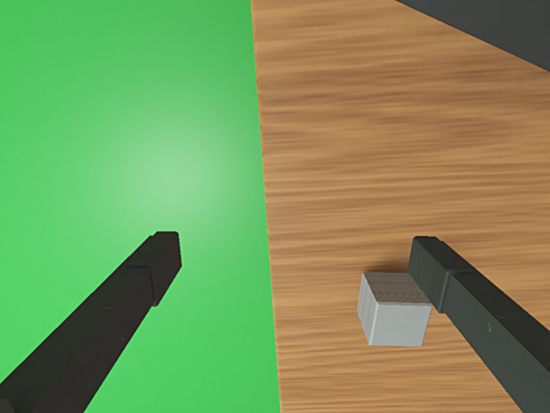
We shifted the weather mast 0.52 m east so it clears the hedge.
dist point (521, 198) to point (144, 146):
0.843 m
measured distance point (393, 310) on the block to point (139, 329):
1.114 m
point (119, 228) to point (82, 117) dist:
0.336 m
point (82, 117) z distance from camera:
0.801 m
